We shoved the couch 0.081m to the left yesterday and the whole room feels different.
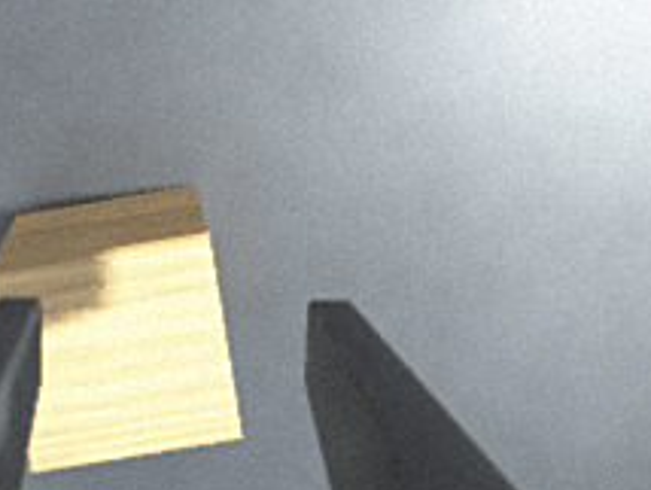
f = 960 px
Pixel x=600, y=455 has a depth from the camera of 0.27m.
